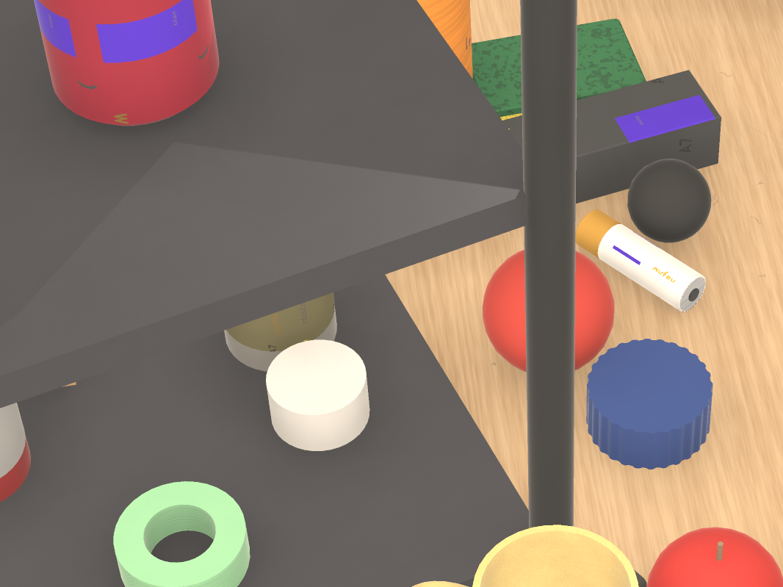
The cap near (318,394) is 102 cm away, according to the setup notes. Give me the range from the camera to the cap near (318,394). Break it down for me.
Distance from the camera ≈ 102.0 cm (your figure)
There's nothing to calculate: the depth is 102.0 cm.
